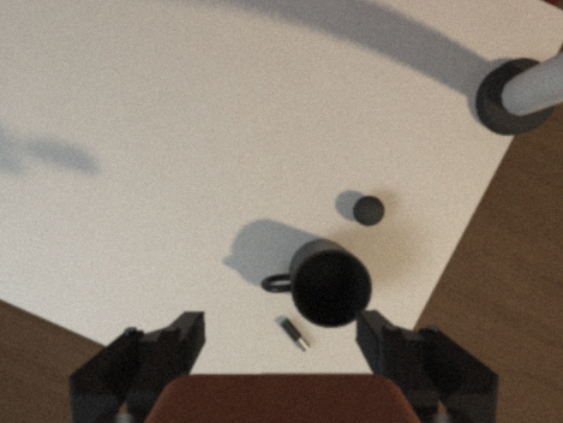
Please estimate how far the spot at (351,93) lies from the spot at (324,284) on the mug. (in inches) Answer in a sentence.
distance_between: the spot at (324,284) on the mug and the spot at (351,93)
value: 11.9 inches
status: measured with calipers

Between the spot at (324,284) on the mug and the spot at (351,93), the distance is 11.9 inches.

